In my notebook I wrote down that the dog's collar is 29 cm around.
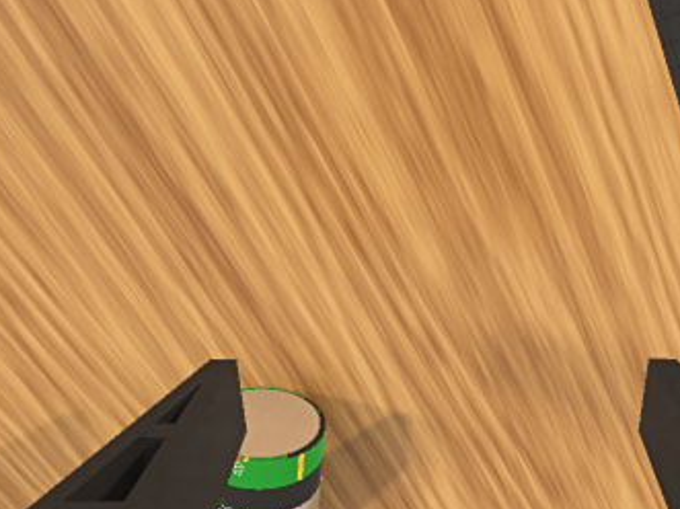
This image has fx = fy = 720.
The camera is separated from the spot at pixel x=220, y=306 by 15.5 cm.
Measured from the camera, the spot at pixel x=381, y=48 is 13.2 cm away.
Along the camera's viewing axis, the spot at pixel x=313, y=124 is 13.8 cm out.
